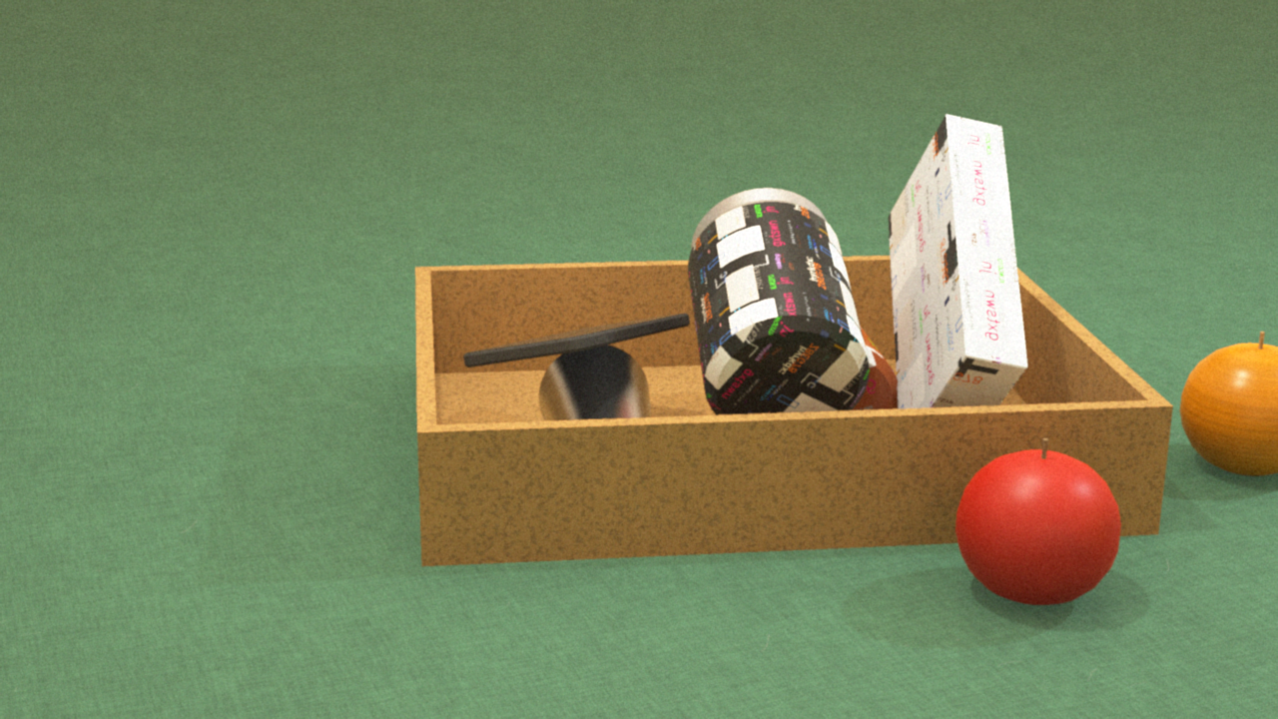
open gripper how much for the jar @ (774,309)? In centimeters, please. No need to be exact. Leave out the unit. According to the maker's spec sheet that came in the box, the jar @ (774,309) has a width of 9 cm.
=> 9
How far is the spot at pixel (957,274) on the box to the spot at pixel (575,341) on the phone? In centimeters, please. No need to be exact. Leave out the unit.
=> 22
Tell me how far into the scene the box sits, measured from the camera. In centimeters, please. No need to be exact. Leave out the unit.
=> 104
